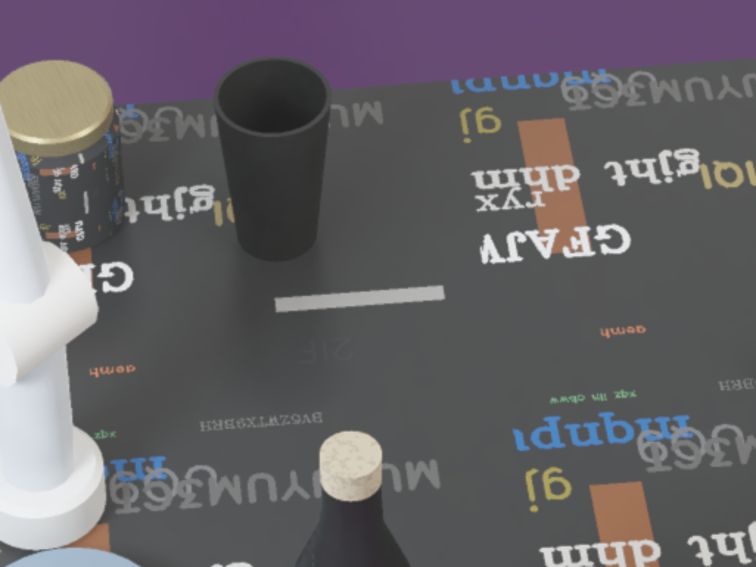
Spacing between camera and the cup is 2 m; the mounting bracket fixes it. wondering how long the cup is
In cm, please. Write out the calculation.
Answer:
Distance ≈ 200.0 cm (given)
Endpoints: (272, 56), (272, 261)
Apparent size = 261 − 56 = 205 px
Focal length ≈ 3460 px
Physical size = distance × apparent size / focal length = 200.0 × 205 / 3460 = 11.8 cm
